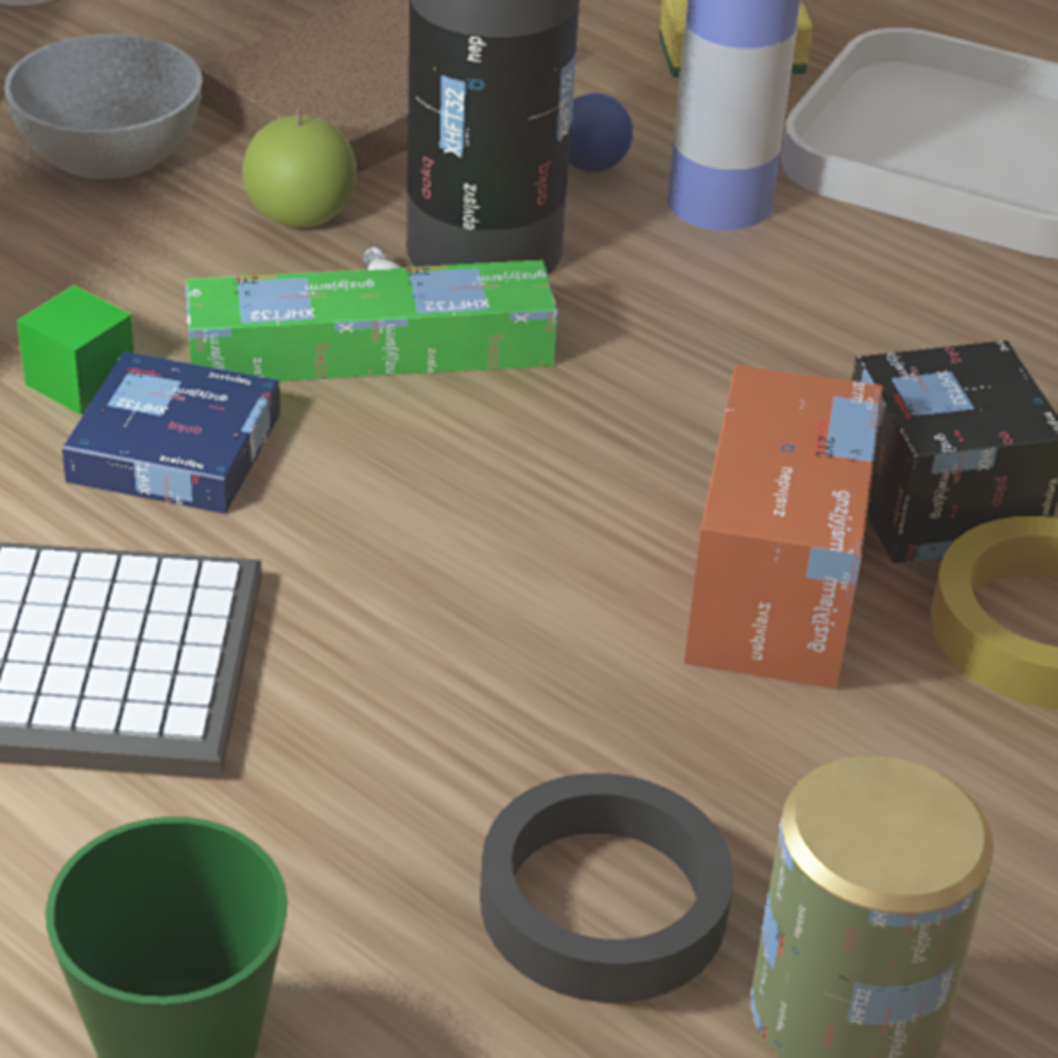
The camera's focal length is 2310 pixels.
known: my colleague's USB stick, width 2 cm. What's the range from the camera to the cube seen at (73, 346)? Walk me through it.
True size: about 5.2 cm
Endpoints: (21, 318), (112, 368)
Size in pixels = sqrt((112 - 21)^2 + (368 - 318)^2) = 104 px
Distance = focal length * true size / size in pixels = 2310 * 5.2 / 104 = 115.5 cm
